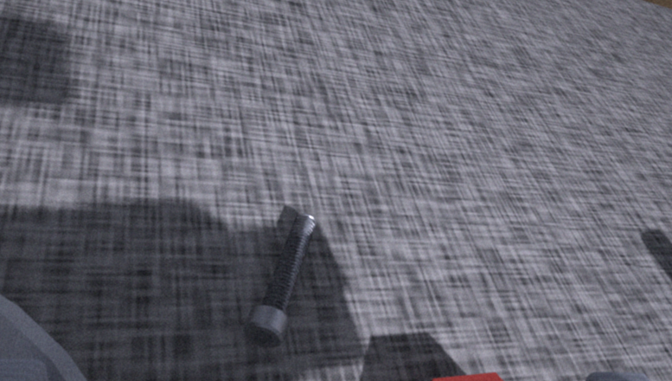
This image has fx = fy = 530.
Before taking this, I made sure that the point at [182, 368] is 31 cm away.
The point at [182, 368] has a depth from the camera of 31 cm.
